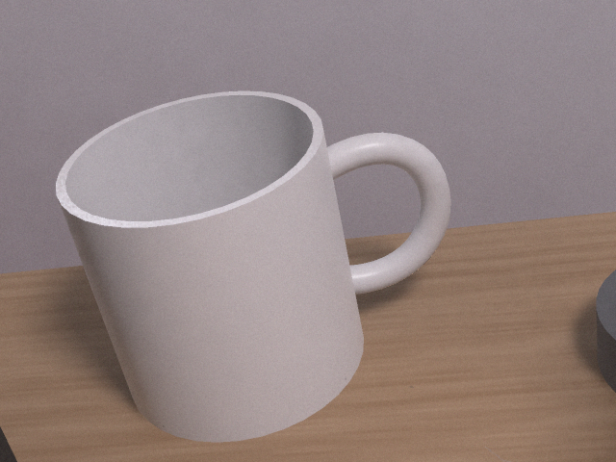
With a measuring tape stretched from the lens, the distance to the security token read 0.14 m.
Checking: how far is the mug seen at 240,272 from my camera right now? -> Roughly 0.265 m from the viewpoint.
